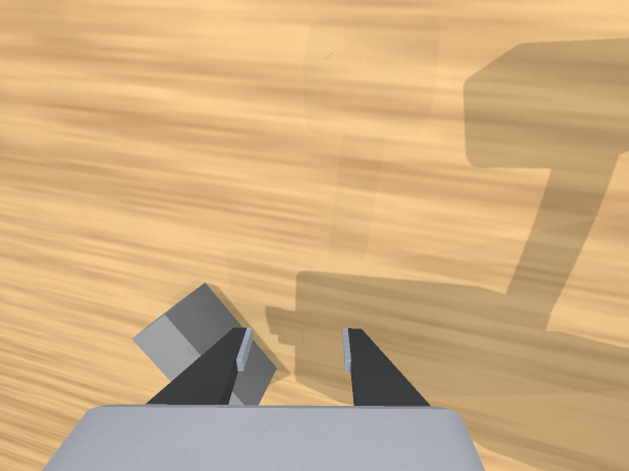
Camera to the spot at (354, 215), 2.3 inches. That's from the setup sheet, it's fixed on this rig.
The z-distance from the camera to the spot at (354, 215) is 2.3 inches.
